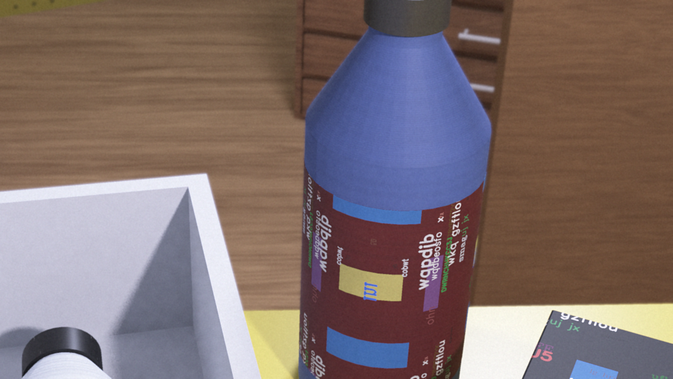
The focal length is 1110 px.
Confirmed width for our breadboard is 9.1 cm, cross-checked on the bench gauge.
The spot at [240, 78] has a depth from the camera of 261.5 cm.
